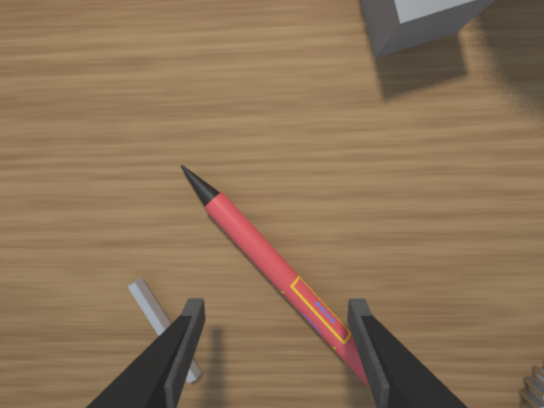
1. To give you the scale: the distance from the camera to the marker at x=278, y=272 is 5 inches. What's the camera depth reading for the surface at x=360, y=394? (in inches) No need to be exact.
about 5 inches
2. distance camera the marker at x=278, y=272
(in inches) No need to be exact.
5 inches
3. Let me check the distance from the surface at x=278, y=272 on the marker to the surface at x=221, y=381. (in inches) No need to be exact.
about 2 inches
